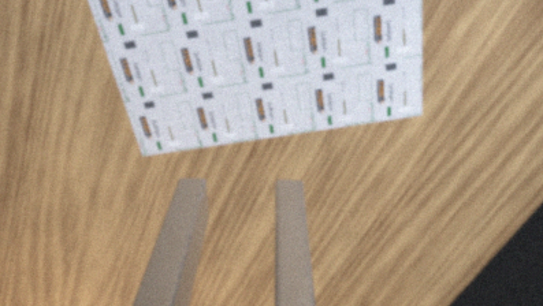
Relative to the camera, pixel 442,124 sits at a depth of 0.424 metres.
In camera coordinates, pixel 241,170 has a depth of 0.452 metres.
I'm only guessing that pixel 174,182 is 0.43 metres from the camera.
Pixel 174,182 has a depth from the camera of 0.46 metres.
